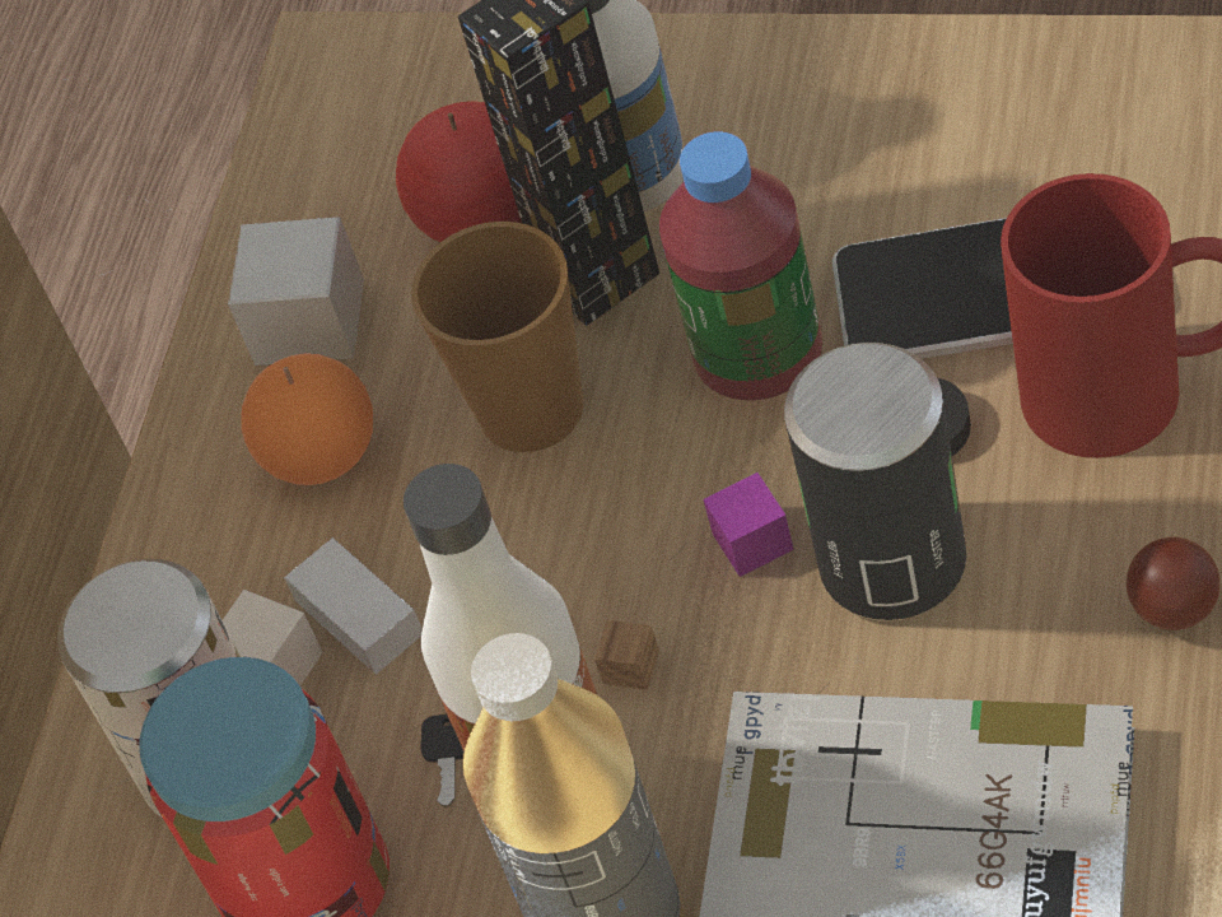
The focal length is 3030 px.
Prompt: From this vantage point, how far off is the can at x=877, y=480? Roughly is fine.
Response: 125 cm

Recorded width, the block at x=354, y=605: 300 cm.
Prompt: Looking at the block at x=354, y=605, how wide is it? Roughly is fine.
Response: It looks closer to 3 cm, so I'd double-check that 300 cm.

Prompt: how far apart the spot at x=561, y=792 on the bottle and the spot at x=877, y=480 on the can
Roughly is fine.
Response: 21 cm

